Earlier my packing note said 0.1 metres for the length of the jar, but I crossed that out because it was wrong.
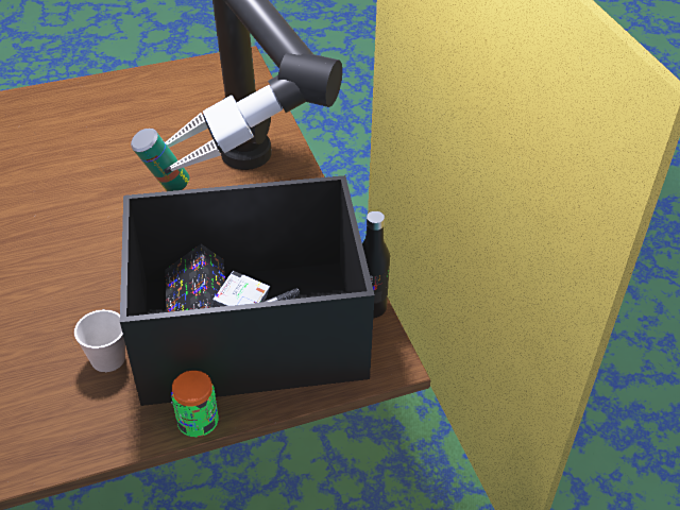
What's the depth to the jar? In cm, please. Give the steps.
True span ≈ 11.3 cm
Endpoints: (189, 371), (200, 436)
Apparent span = √((200 − 189)² + (436 − 371)²) = 66 px
Focal length ≈ 890 px
Distance = focal length × true span / apparent span = 890 × 11.3 / 66 = 152.4 cm
